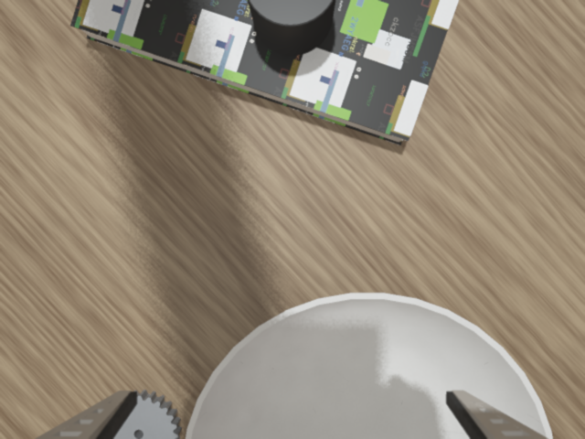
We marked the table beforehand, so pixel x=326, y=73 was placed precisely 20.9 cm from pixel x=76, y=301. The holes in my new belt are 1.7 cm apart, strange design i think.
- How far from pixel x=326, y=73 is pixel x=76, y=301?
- 20.9 cm
